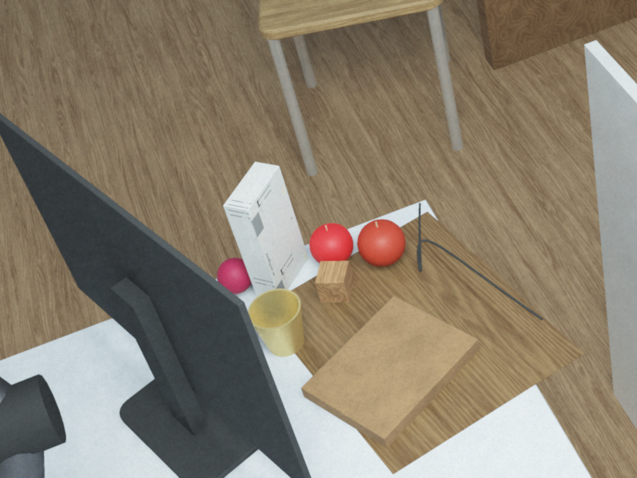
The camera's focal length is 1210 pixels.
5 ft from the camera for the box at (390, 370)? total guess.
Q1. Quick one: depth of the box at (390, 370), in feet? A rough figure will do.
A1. ~6 ft

